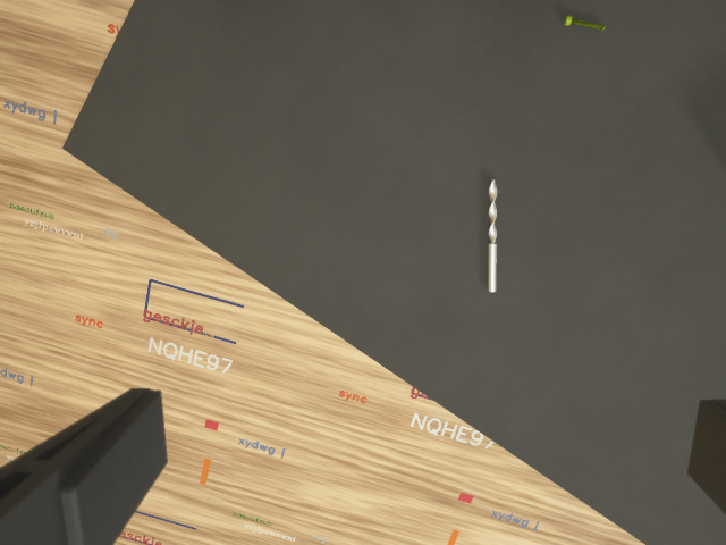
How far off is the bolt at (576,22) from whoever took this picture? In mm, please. 331 mm
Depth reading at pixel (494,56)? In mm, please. 344 mm
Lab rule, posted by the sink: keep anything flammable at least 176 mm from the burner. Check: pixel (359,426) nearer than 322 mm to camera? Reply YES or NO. NO
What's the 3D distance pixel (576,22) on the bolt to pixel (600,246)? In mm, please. 149 mm
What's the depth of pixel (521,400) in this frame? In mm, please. 410 mm
